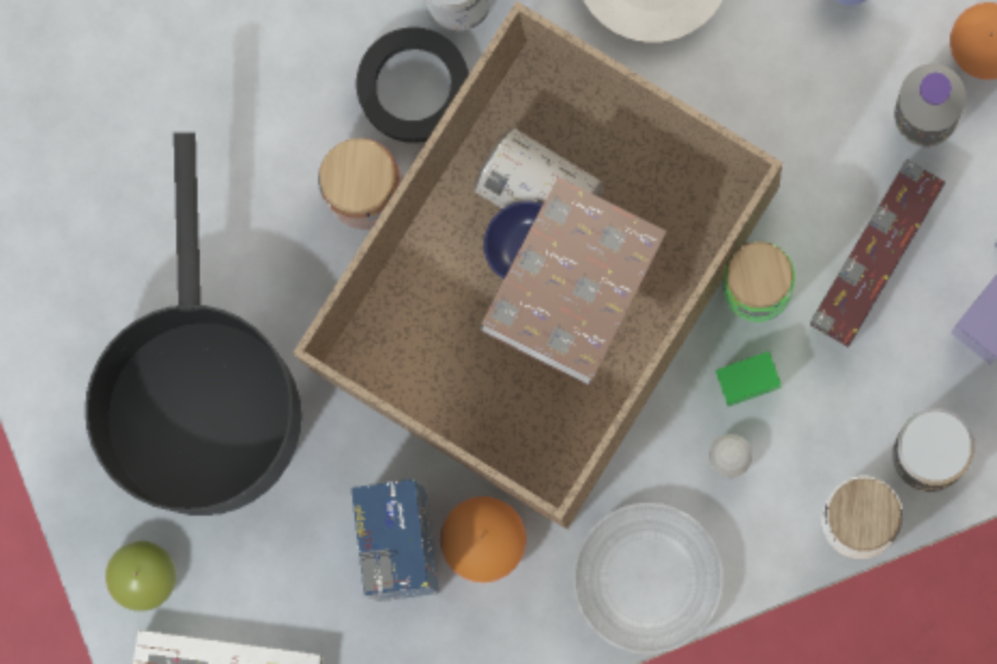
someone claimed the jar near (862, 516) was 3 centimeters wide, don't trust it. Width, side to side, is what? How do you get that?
Distance from the camera ≈ 373.0 cm
Opposite edges: (824, 517), (901, 517)
Apparent span = 901 - 824 = 77 px
Focal length ≈ 3900 px
Physical span = distance from the camera · apparent span / focal length = 373.0 · 77 / 3900 = 7.4 cm
